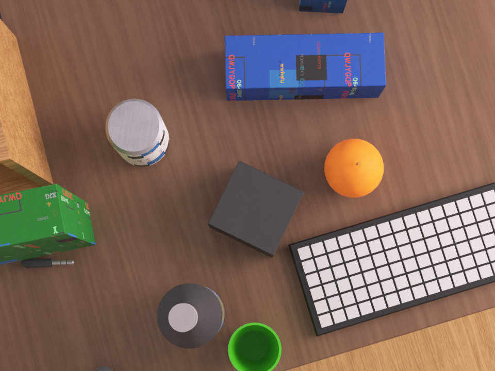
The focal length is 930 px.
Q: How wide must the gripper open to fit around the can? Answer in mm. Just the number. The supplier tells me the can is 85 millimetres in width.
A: 85
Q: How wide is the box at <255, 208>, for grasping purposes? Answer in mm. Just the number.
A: 112
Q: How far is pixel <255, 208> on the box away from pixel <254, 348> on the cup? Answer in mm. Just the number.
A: 227
